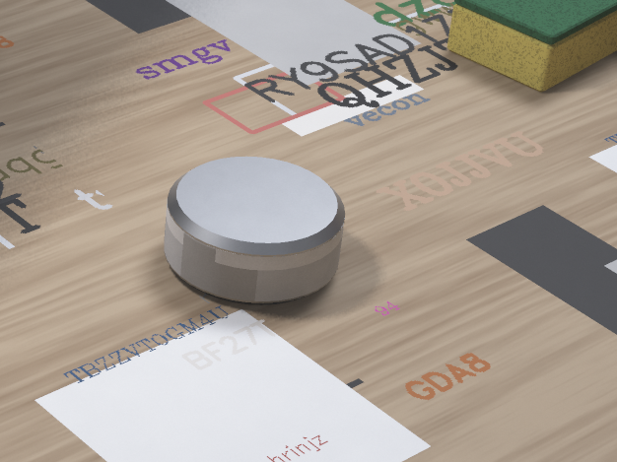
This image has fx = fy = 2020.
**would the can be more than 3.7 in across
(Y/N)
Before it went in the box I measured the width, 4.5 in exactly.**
Y

